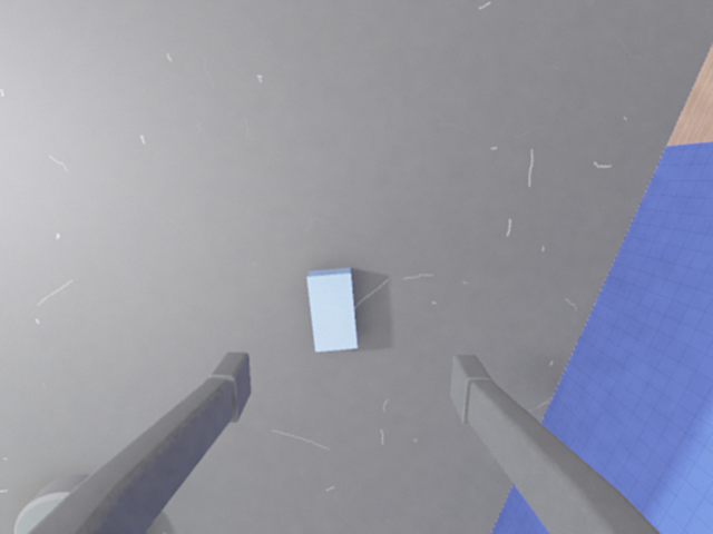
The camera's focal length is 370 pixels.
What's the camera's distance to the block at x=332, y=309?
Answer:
Roughly 25 centimetres from the viewpoint.
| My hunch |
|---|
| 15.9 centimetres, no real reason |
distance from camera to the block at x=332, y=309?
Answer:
Looks like 25 centimetres.
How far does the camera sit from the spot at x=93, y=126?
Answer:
I'd say 23.3 centimetres.
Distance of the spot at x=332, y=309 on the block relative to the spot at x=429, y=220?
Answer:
Estimated: 8.9 centimetres.
